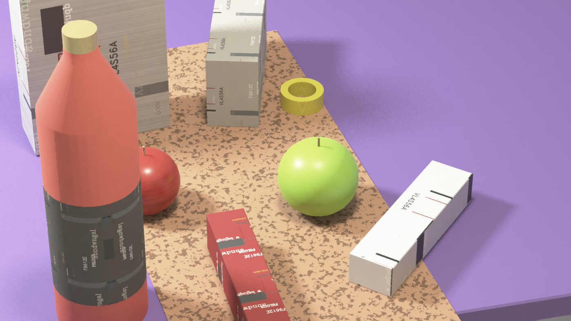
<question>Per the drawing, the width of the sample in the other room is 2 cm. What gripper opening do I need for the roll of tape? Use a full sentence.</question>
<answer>The true width of the roll of tape is 5 cm.</answer>
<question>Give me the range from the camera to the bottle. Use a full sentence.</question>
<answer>The distance between the lens and the bottle is 144 cm.</answer>
